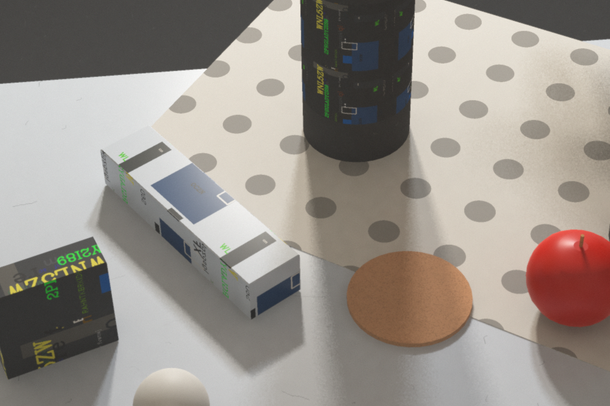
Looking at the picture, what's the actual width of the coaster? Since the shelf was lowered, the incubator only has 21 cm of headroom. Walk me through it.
Distance from the camera: about 103.8 cm
Edge pixels: (347, 299), (472, 299)
Size in the image = 472 - 347 = 125 px
Focal length: about 1440 px
Actual size = distance from the camera * size in the image / focal length = 103.8 * 125 / 1440 = 9.0 cm
